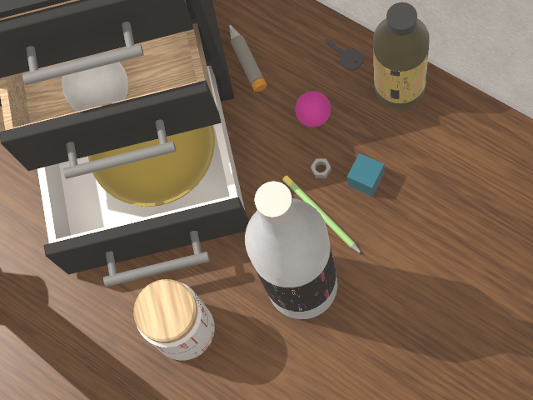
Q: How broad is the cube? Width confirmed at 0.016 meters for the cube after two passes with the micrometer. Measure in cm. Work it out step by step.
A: True size ~ 1.6 cm, as given
So the width is 1.6 cm.
